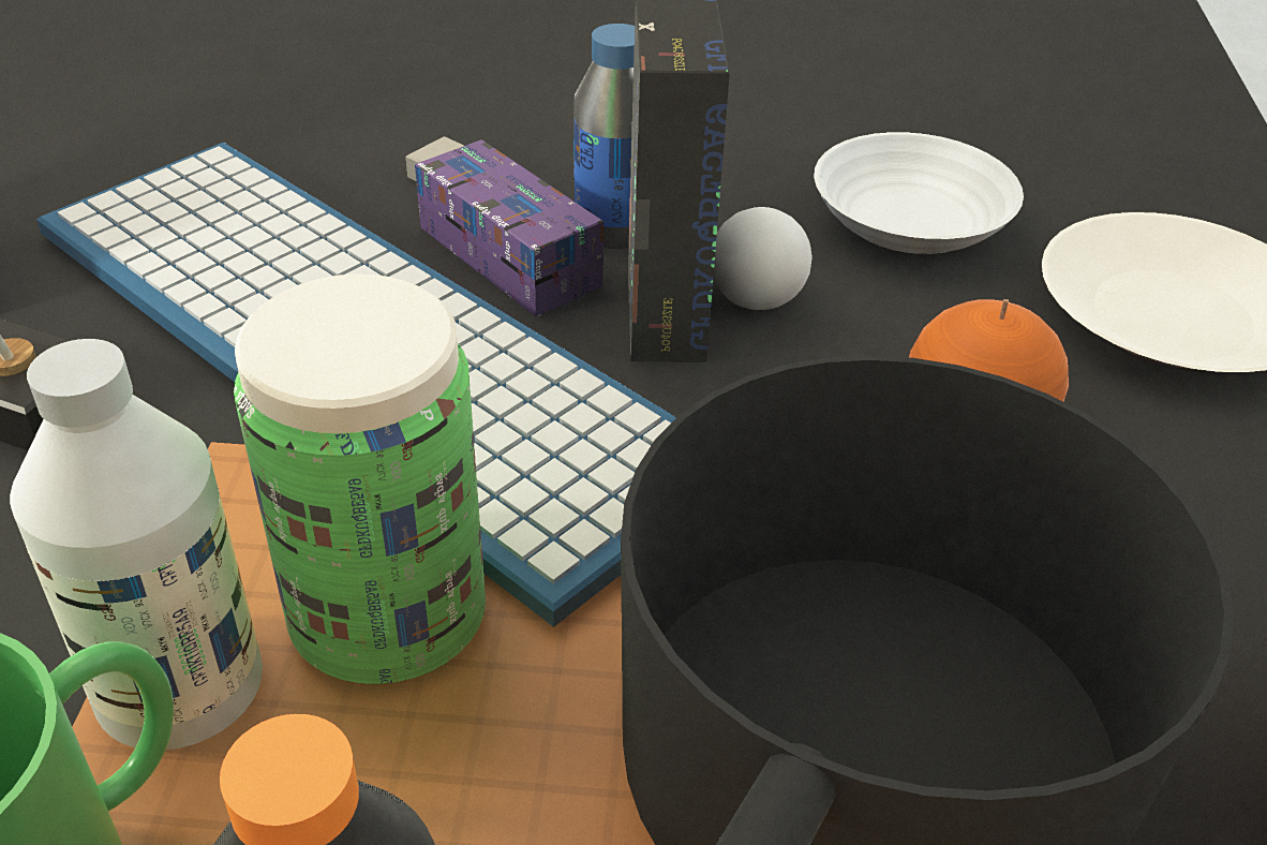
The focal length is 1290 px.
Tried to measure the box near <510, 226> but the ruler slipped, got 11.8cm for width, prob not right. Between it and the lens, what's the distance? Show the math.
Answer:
True span ≈ 6.4 cm
Opposite edges: (474, 269), (542, 181)
Span in the image = √((542 − 474)² + (269 − 181)²) = 111 px
Distance = focal length × true span ÷ span in the image = 1290 × 6.4 ÷ 111 = 74.4 cm
